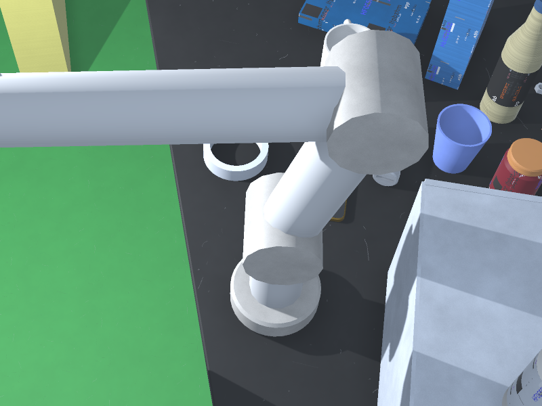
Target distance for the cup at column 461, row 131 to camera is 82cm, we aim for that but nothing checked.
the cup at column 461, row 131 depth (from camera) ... 118.7cm
